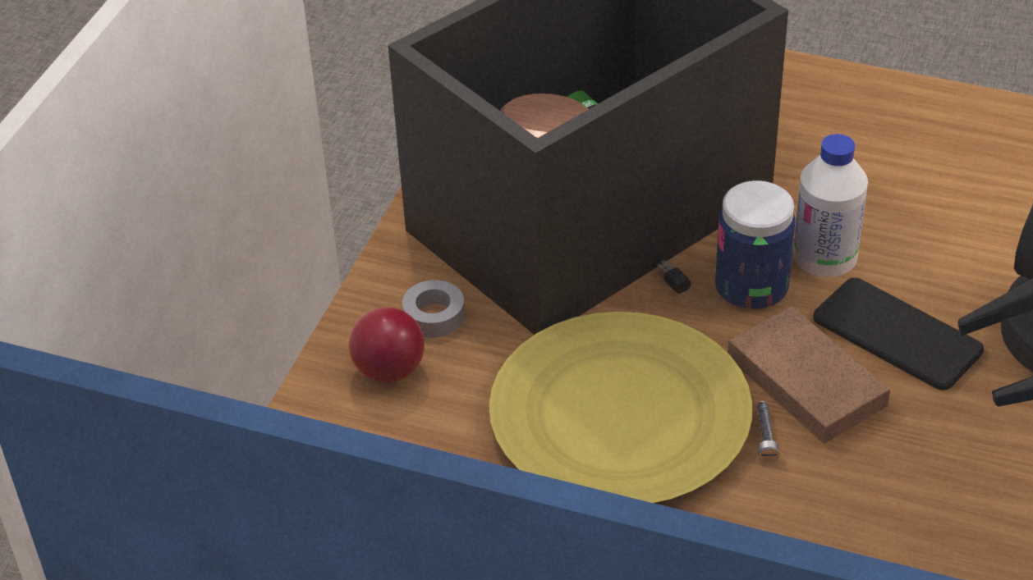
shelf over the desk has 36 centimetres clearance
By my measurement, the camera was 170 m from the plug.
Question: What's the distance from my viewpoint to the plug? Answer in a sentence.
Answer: Roughly 172 centimetres. The 170 m figure must have the wrong number or unit.

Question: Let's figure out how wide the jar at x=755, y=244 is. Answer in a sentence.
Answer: My estimate is 7 centimetres.

